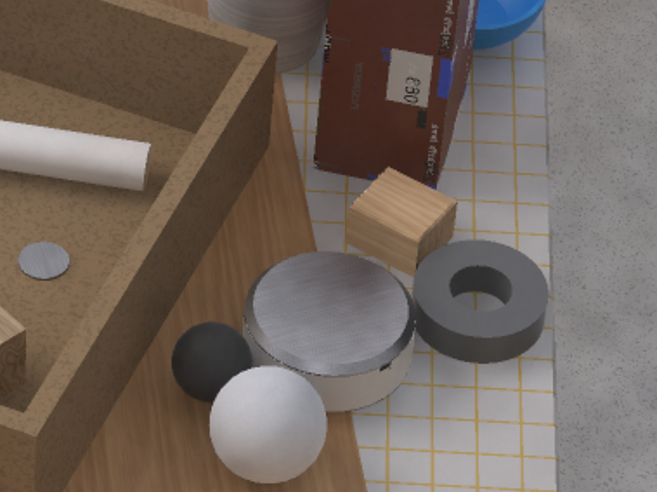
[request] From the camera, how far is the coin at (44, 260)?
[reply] about 7.2 ft
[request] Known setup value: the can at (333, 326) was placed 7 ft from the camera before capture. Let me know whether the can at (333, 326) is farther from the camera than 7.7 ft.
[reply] no
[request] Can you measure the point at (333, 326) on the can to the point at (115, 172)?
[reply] about 0.5 ft
